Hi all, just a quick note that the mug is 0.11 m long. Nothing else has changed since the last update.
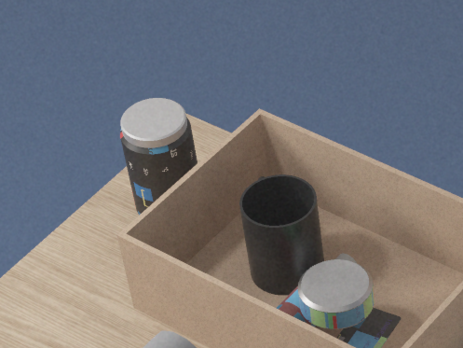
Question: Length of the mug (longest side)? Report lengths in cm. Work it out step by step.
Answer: Physical span = 11.0 cm (your figure)
No estimate is needed, so the answer is 11.0 cm.
